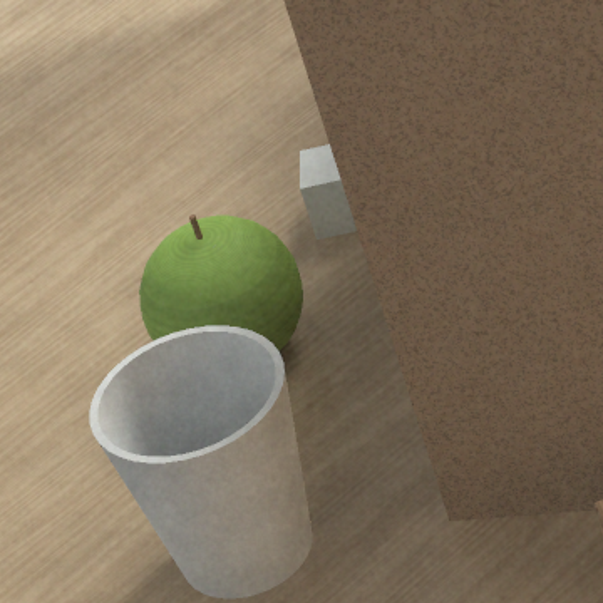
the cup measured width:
6 cm
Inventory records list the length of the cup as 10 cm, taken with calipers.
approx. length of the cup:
10 cm
